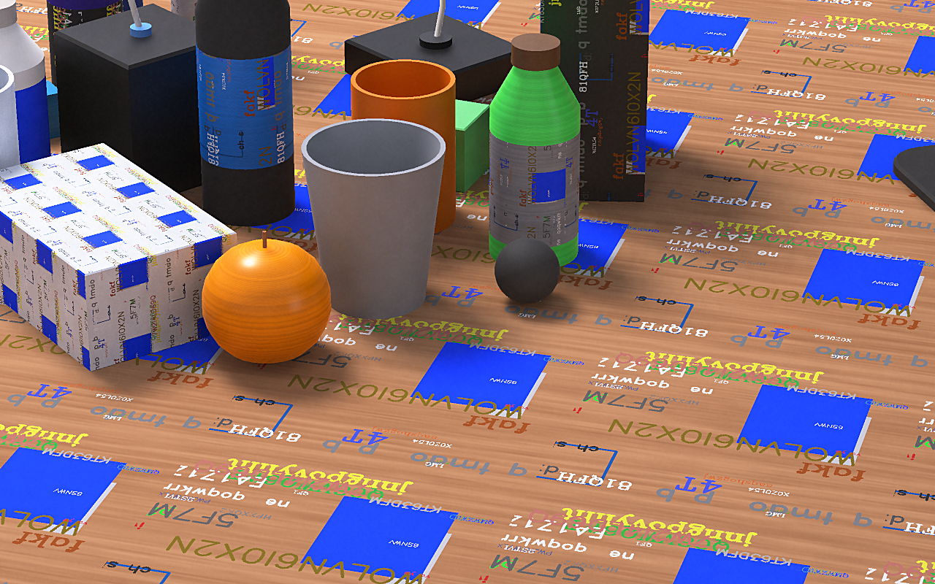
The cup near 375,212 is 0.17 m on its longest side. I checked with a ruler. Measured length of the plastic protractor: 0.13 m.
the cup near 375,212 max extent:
0.17 m
